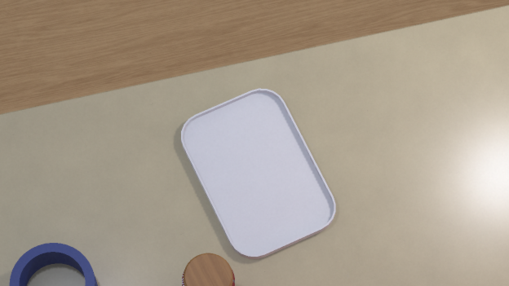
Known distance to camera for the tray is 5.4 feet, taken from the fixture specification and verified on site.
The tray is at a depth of 5.4 feet.
